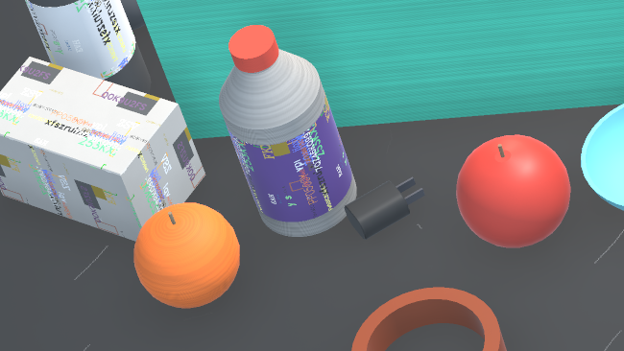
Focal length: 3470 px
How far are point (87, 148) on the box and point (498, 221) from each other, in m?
0.29 metres
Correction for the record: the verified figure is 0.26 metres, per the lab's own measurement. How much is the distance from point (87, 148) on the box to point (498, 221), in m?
0.26 metres
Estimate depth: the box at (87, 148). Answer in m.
2.08 metres
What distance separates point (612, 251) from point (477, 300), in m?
0.09 metres
